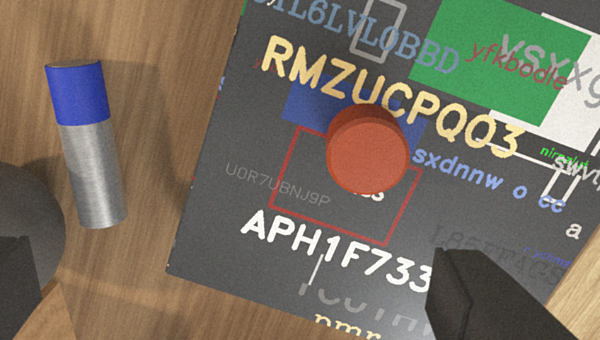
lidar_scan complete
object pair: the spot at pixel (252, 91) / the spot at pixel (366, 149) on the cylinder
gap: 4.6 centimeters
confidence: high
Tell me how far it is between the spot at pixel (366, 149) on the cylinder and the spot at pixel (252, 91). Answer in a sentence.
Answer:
Going straight from the spot at pixel (366, 149) on the cylinder to the spot at pixel (252, 91) covers 4.6 centimeters.
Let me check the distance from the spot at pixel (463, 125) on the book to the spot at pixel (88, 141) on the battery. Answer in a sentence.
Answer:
The segment joining the spot at pixel (463, 125) on the book and the spot at pixel (88, 141) on the battery has a length of 14.5 centimeters.
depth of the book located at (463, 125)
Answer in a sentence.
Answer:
The book located at (463, 125) sits 16.8 centimeters from the camera.
